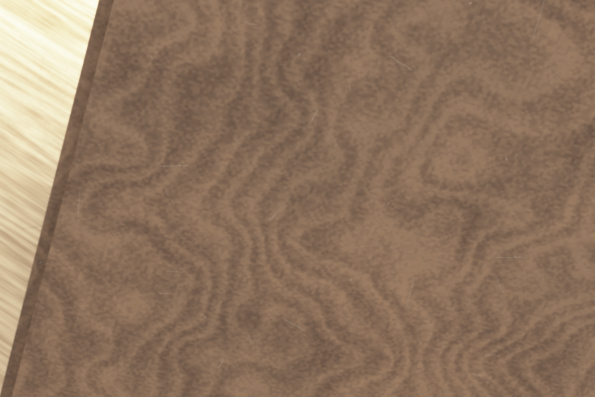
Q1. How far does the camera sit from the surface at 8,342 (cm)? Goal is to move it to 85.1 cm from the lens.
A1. 74.3

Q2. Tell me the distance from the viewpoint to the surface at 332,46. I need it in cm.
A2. 36.5

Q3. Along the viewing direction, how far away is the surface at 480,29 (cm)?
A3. 36

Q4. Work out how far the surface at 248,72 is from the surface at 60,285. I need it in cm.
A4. 8.9

